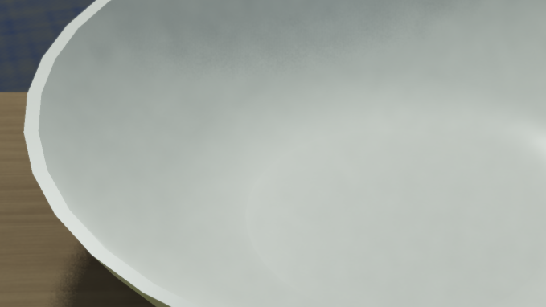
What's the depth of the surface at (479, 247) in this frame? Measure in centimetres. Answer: Close to 32.1 centimetres.
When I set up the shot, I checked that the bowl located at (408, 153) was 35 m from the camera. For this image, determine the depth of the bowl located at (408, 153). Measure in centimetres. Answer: That 35 m doesn't fit this picture. I'd estimate 35 centimetres.
